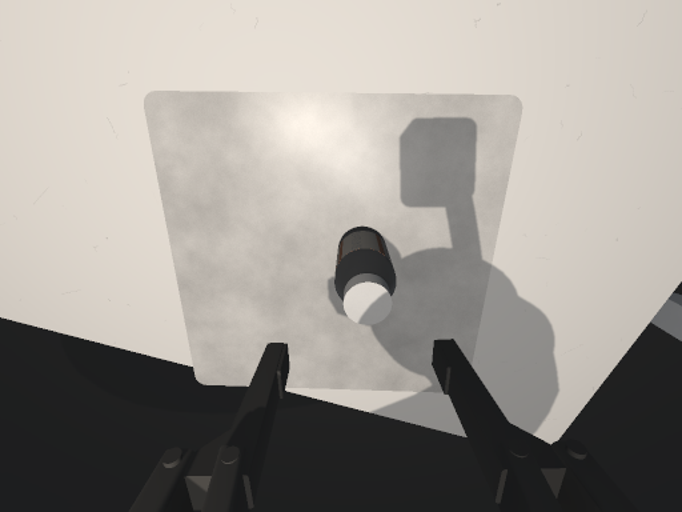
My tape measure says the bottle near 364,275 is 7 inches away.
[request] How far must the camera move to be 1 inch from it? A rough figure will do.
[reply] 6 inches.
